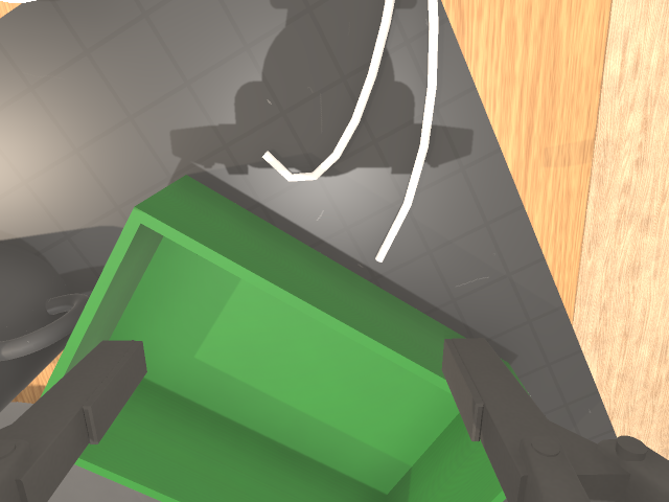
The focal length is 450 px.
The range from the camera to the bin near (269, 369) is 318 mm.
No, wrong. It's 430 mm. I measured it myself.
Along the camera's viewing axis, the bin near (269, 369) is 430 mm out.
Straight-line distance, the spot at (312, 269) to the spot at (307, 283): 30 mm.
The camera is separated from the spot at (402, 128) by 359 mm.
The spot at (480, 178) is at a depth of 373 mm.
